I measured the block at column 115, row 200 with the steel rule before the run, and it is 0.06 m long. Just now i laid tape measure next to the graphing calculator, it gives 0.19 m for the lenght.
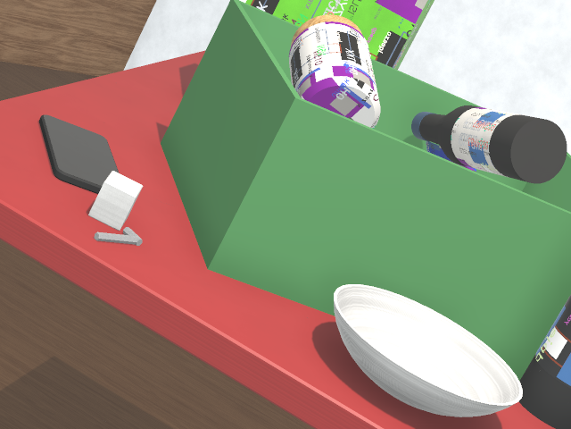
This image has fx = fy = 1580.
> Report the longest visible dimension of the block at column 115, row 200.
0.06 m
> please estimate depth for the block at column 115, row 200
1.82 m
